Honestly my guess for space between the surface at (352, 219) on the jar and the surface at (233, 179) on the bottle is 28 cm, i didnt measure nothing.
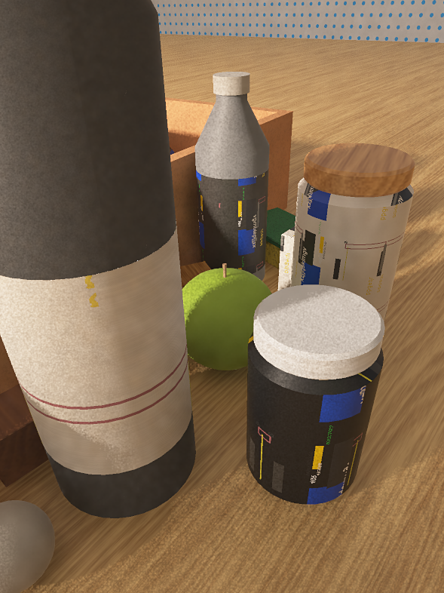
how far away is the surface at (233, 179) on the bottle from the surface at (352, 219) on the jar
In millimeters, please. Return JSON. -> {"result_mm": 137}
